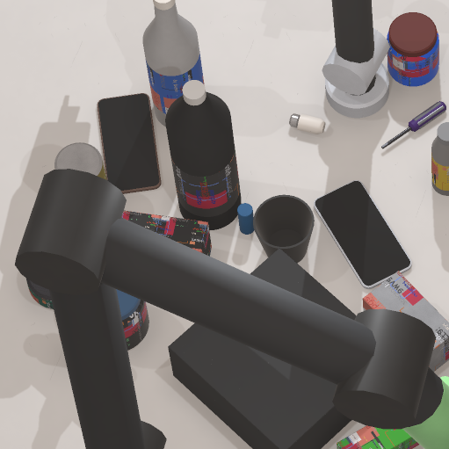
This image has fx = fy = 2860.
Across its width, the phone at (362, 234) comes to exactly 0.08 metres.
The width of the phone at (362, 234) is 0.08 metres.
